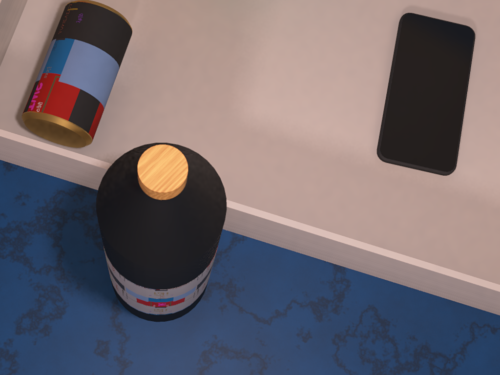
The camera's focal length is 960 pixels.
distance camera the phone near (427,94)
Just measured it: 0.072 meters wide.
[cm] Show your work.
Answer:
Real size: about 7.2 cm, as given
Edges: (388, 87), (465, 100)
Size in pixels = sqrt((465 - 388)^2 + (100 - 87)^2) = 78 px
Depth = focal length * real size / size in pixels = 960 * 7.2 / 78 = 88.6 cm
